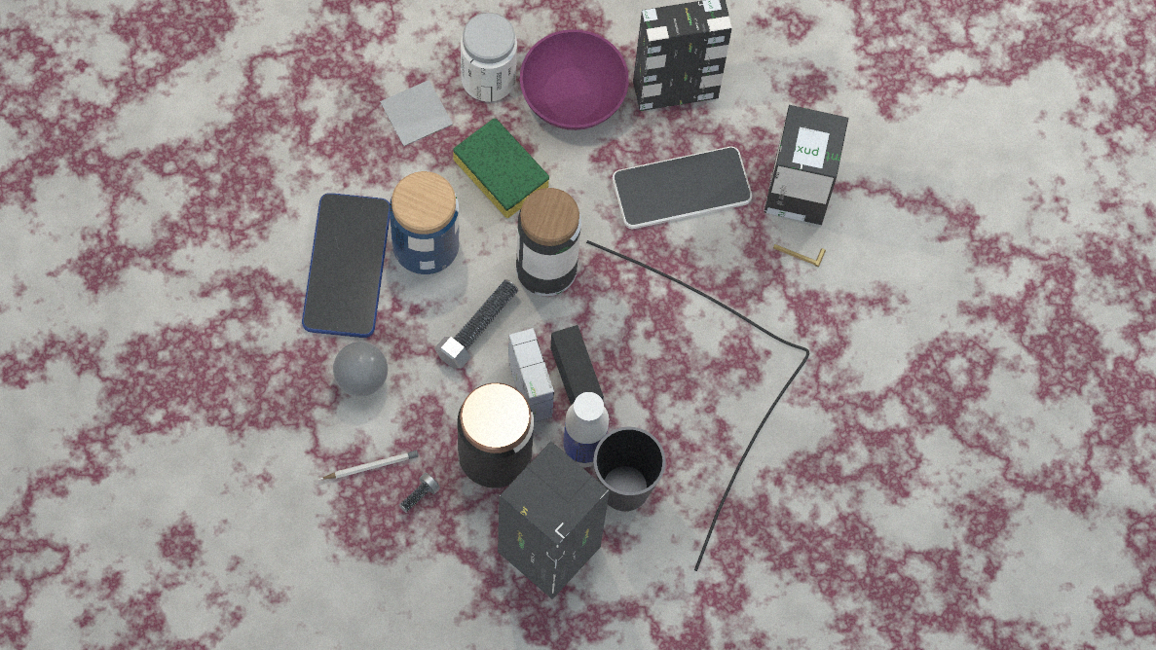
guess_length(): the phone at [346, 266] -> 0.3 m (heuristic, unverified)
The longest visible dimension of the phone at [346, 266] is 0.16 m.
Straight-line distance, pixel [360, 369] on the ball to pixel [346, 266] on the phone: 0.14 m.
